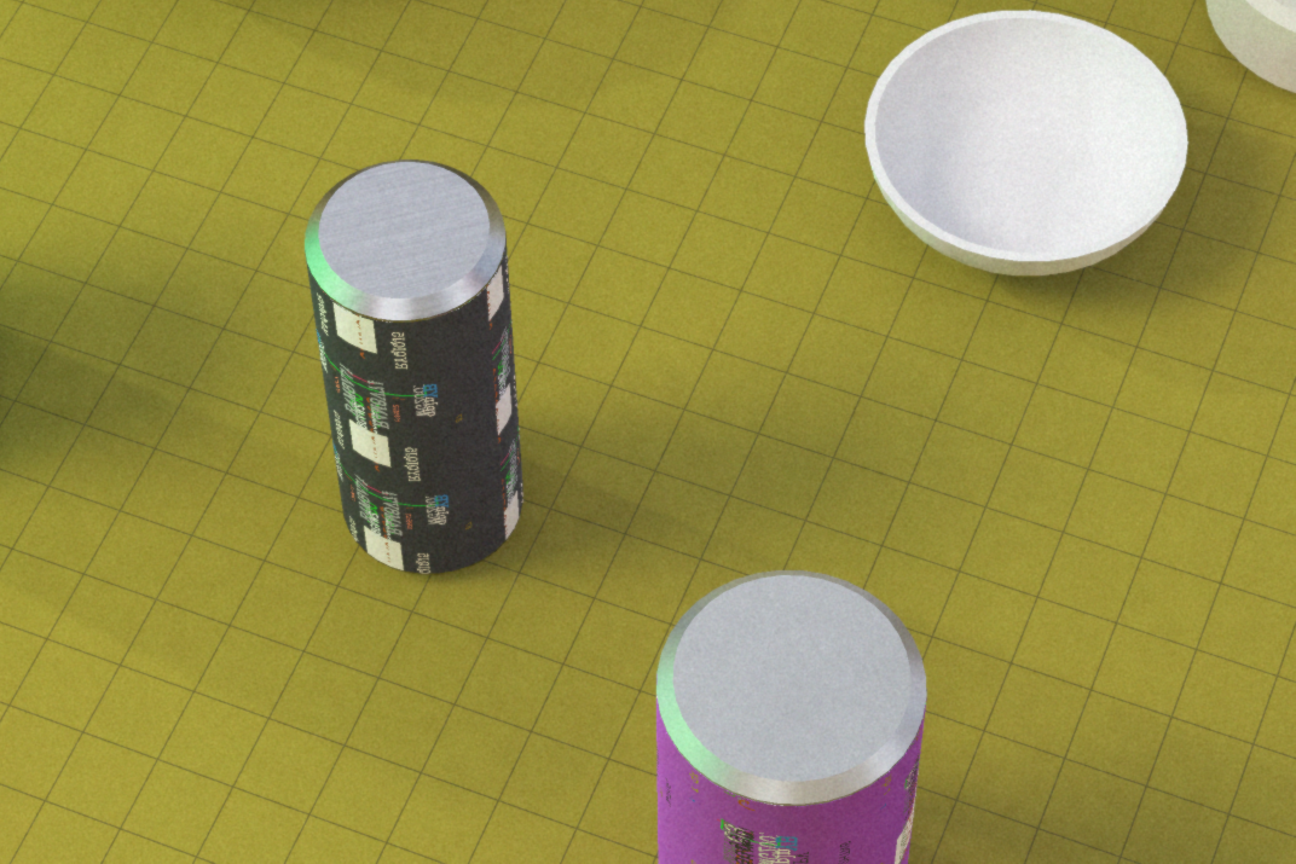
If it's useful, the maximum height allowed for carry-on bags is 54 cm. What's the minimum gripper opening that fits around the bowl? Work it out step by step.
Depth ≈ 107.5 cm
Opposite edges: (866, 143), (1186, 143)
Size in pixels = 1186 - 866 = 320 px
Focal length ≈ 3570 px
Actual size = depth * size in pixels / focal length = 107.5 * 320 / 3570 = 9.6 cm
